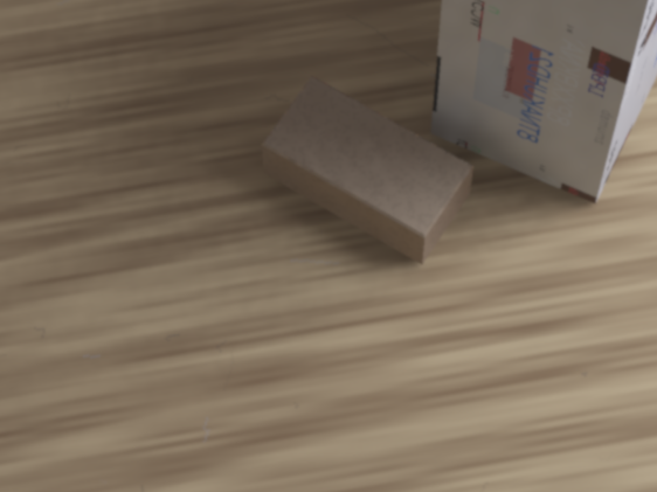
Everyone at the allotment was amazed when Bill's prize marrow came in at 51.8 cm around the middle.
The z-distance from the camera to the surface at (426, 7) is 78.3 cm.
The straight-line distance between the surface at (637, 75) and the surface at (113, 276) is 19.3 cm.
